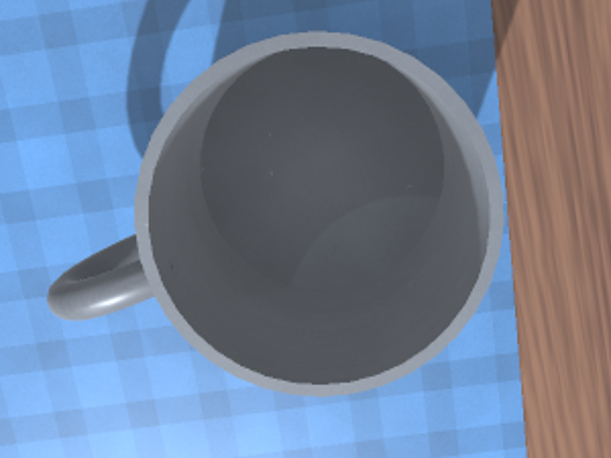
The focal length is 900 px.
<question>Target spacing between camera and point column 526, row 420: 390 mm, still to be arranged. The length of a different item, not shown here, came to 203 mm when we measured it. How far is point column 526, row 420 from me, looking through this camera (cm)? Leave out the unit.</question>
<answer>30.1</answer>
